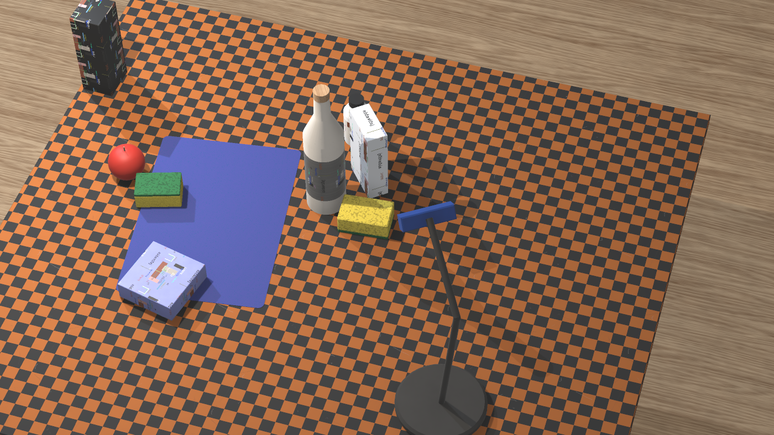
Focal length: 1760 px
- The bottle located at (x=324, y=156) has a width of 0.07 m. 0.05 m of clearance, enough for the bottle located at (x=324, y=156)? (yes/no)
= no
